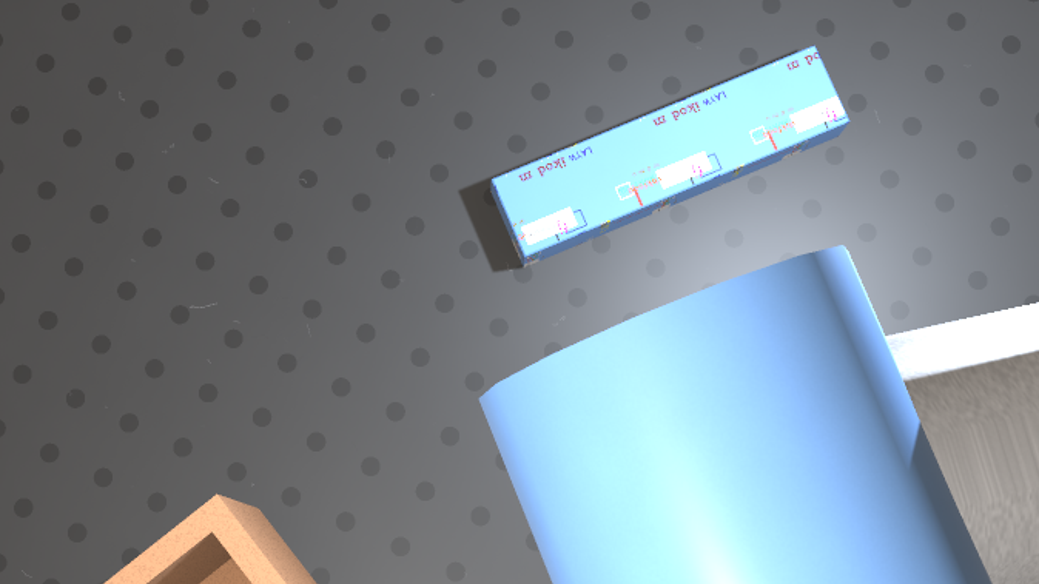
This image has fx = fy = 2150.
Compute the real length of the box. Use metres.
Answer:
roughly 0.18 meters
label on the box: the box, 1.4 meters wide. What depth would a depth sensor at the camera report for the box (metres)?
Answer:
roughly 1.089 meters
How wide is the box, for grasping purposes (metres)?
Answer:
I think there's been a mix-up: it looks like 0.046 meters, not 1.4 meters.
